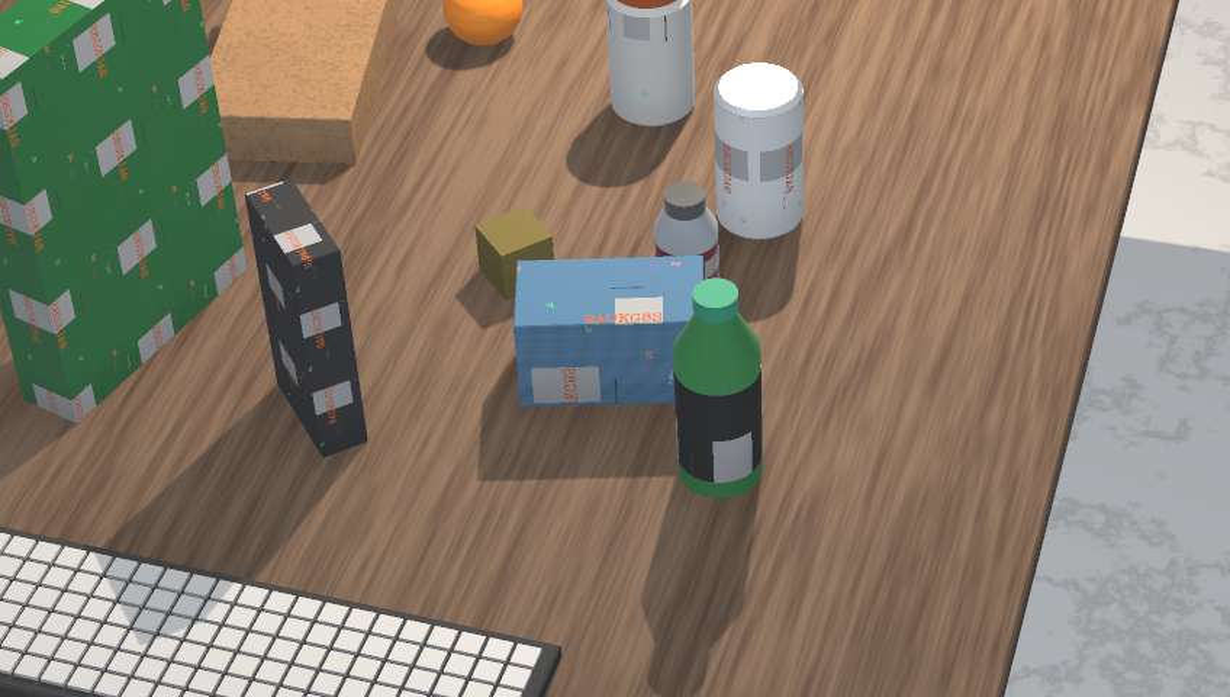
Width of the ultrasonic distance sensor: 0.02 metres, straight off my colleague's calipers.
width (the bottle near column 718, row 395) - 0.06 metres.
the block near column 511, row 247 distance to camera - 2.01 metres.
